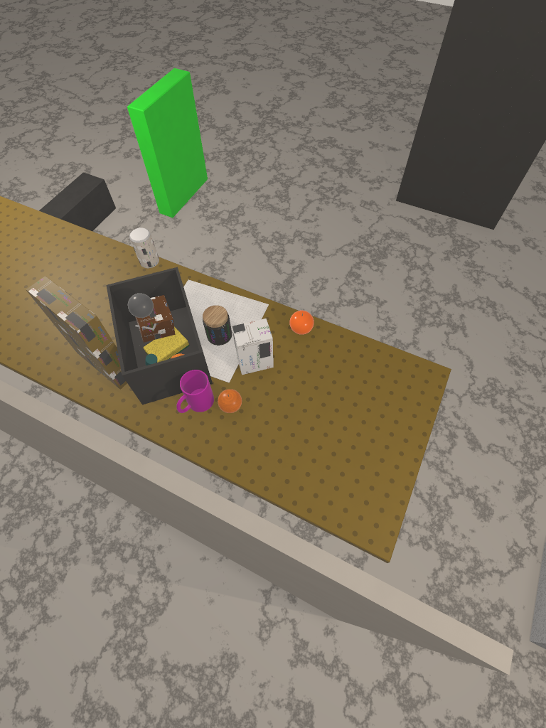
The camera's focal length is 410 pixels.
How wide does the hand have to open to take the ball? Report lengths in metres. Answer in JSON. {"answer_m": 0.064}
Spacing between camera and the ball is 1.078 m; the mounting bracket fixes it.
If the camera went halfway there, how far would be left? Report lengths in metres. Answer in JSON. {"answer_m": 0.539}
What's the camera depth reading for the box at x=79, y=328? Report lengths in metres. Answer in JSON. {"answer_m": 0.904}
